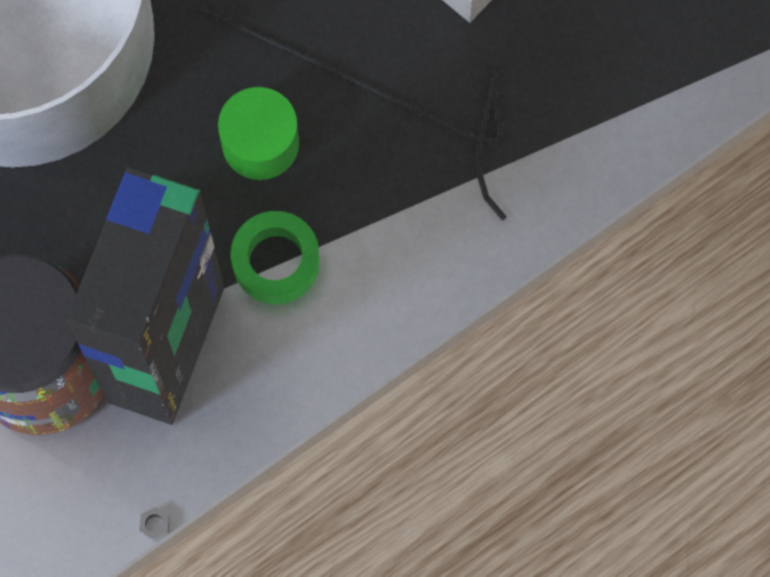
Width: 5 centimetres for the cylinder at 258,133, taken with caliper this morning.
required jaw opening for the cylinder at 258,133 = 5 centimetres.
